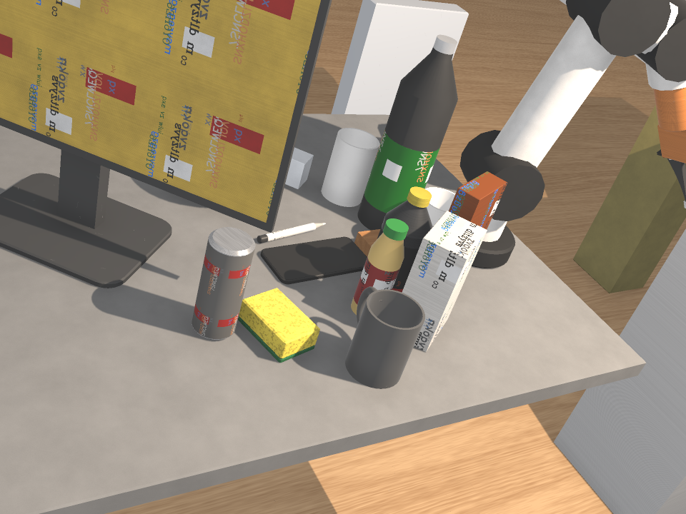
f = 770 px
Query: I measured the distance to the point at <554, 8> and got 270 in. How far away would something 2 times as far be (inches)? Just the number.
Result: 540
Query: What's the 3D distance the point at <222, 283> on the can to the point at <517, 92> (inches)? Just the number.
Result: 161.8
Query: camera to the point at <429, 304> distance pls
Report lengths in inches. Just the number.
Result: 45
